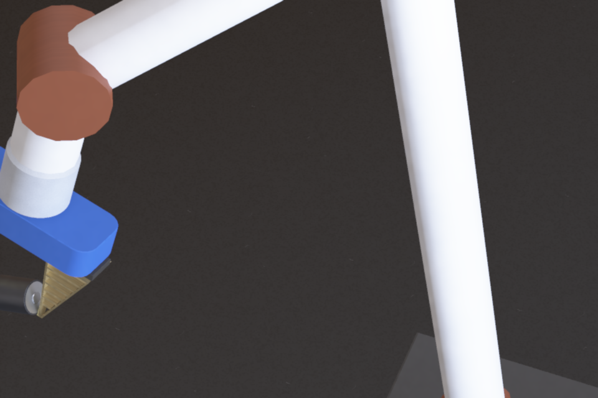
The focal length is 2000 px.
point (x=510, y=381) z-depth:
1.83m
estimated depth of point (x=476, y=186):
1.42m
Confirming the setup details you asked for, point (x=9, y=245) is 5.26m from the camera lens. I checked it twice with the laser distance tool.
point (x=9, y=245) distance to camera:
5.26m
